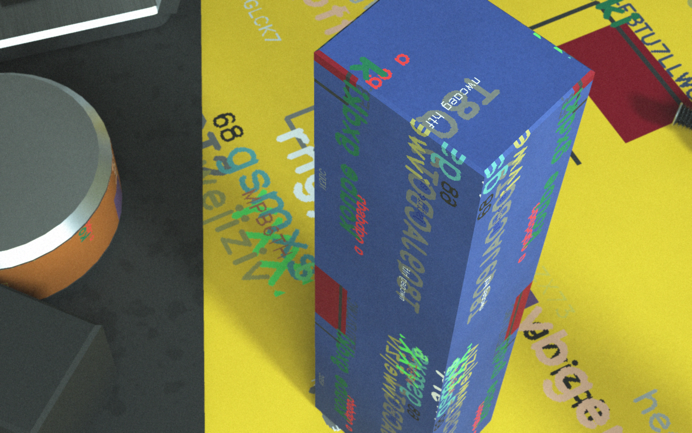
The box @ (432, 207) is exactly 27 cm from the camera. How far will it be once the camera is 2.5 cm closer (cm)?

24.5

